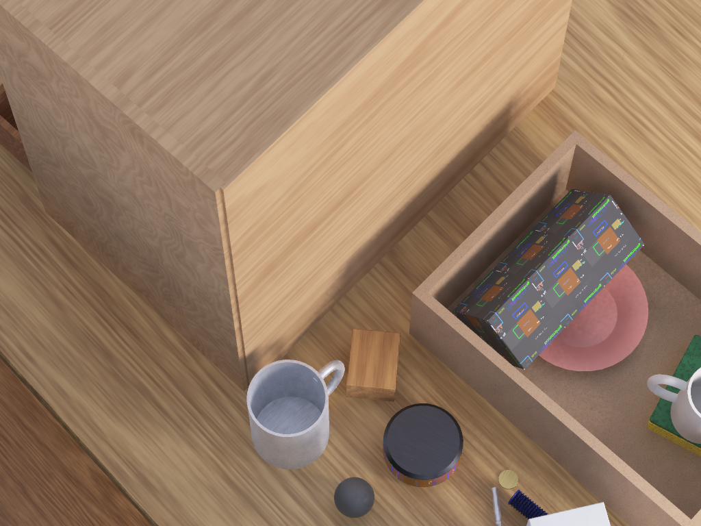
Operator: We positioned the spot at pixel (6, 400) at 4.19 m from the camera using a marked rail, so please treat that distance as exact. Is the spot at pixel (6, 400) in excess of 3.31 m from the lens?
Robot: yes
